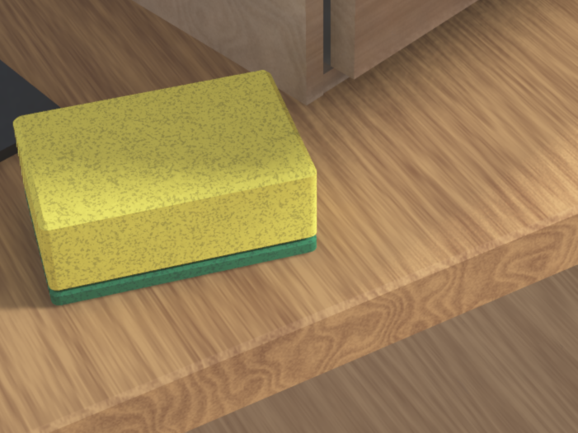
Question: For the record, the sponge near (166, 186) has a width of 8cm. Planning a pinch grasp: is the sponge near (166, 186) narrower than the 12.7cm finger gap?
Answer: Yep.

